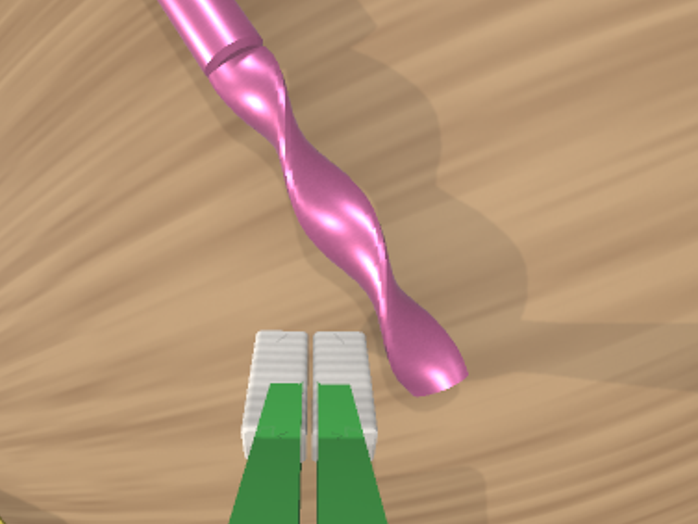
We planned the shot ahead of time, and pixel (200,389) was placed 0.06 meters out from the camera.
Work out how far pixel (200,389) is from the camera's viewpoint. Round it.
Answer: 0.06 meters
